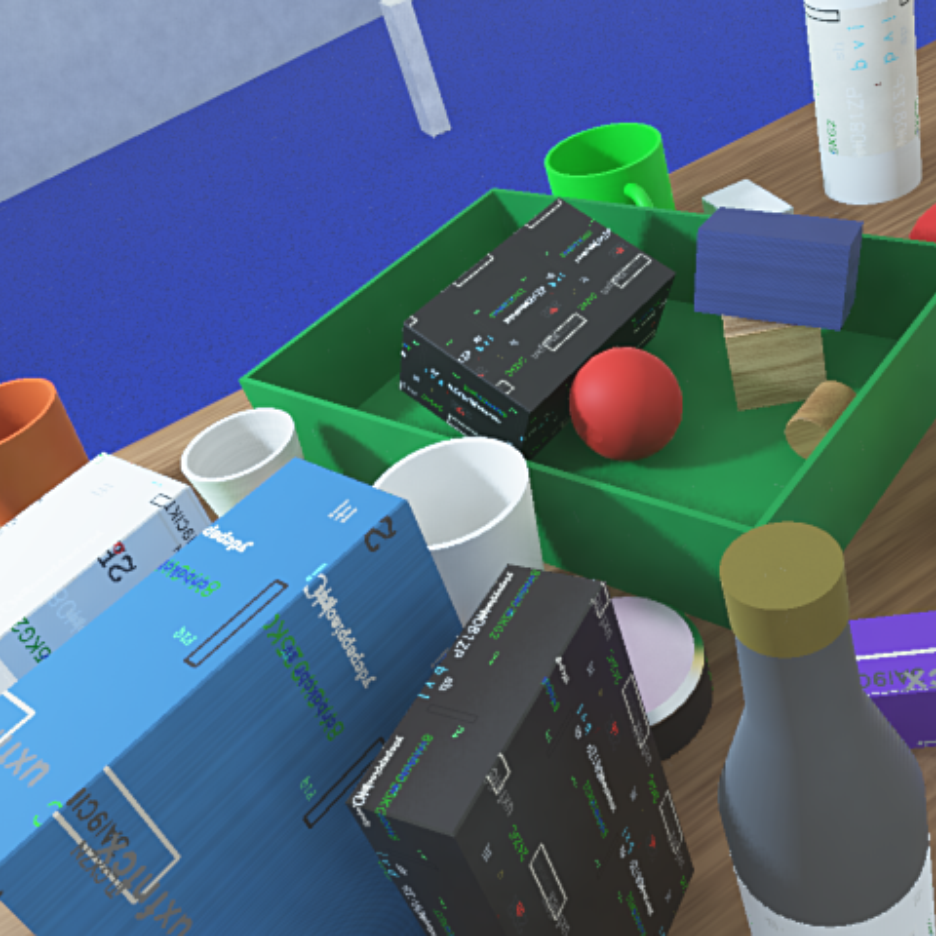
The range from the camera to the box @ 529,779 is 33.8 cm.
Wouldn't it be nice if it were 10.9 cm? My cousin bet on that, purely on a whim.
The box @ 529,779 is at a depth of 33.8 cm.
